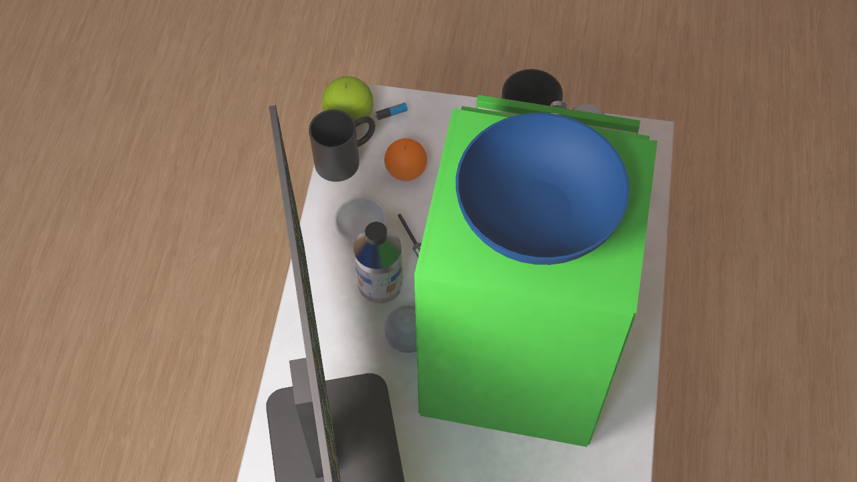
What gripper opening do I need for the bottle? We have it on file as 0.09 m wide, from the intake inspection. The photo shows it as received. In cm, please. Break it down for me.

Physical size ≈ 9.0 cm (from the question)
There's nothing to calculate: the width is 9.0 cm.
